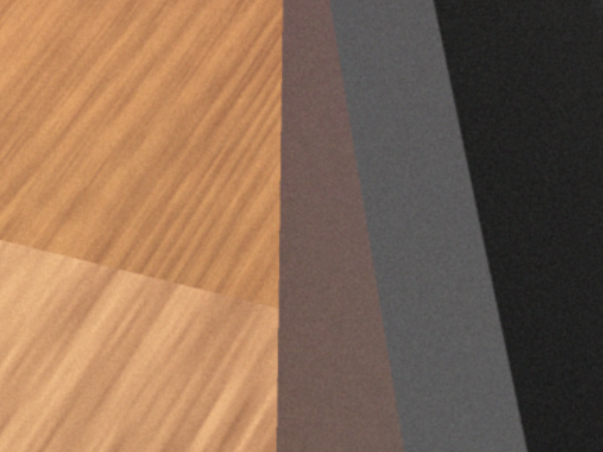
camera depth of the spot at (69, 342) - 27in
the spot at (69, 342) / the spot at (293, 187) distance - 9in
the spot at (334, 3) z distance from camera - 16in
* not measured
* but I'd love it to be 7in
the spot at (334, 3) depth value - 16in
